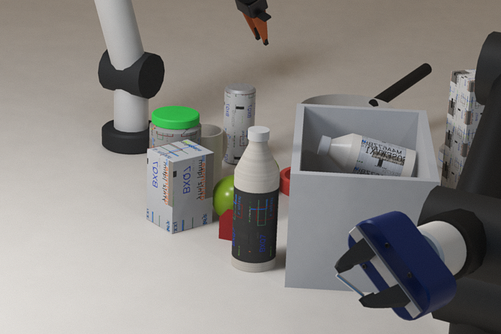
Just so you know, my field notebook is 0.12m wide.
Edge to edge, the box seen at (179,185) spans 0.1m.
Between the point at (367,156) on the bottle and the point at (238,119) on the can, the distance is 0.33m.
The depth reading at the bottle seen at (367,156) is 1.98m.
